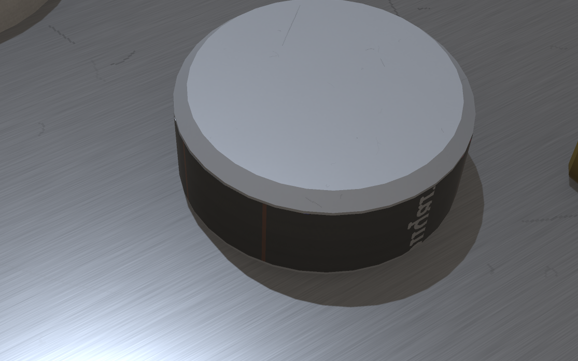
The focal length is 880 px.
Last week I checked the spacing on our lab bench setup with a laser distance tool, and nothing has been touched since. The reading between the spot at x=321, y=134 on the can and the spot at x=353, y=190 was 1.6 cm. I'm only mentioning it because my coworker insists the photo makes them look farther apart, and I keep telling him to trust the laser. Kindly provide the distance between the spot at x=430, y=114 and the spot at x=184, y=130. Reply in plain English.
It comes to 5.2 cm.
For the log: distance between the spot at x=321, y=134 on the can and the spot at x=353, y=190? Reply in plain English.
The stated value is 1.6 cm.
